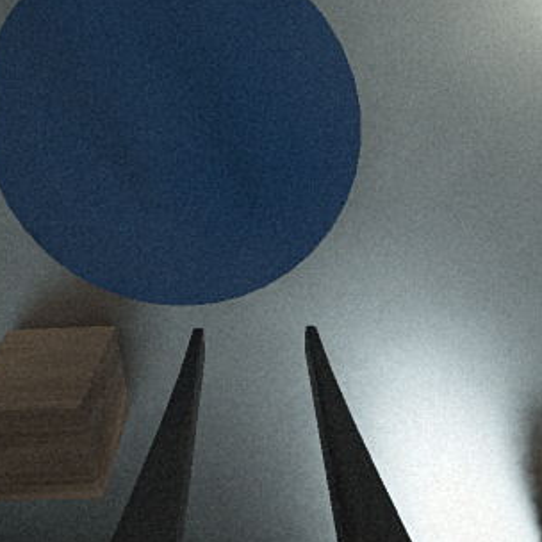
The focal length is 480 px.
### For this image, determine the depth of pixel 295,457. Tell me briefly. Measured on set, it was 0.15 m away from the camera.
Depth: 0.15 m.

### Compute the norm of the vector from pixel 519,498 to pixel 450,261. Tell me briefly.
0.085 m

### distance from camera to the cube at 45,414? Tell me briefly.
0.103 m.

